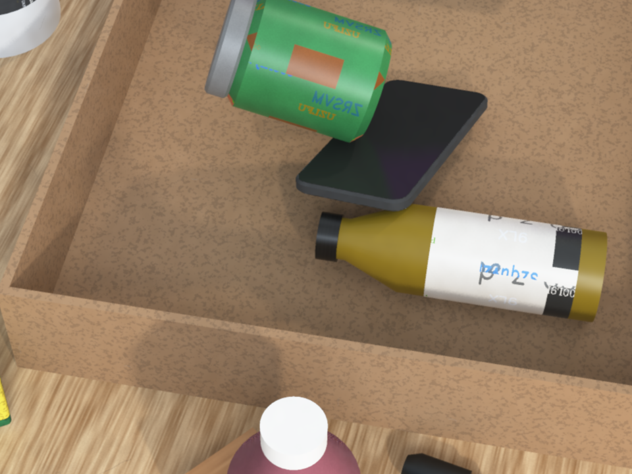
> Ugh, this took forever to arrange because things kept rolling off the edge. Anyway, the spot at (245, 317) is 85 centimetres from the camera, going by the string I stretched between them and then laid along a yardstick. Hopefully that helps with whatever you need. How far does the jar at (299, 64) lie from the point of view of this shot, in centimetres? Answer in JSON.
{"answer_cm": 83.9}
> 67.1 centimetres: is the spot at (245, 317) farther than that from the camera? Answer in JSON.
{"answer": true}
